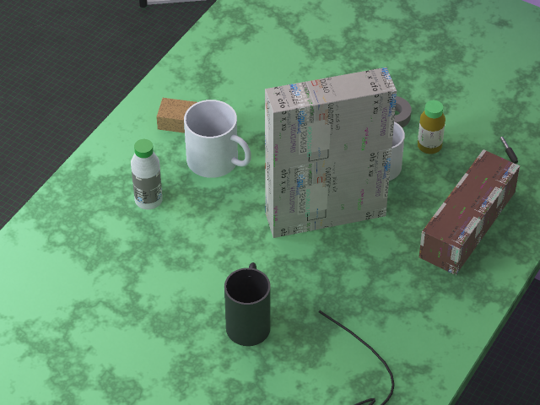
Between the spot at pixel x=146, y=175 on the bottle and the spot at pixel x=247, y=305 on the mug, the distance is 0.32 m.
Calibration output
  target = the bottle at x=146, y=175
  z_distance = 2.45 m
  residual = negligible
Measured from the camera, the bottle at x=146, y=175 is 2.45 m away.
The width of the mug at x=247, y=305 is 0.07 m.
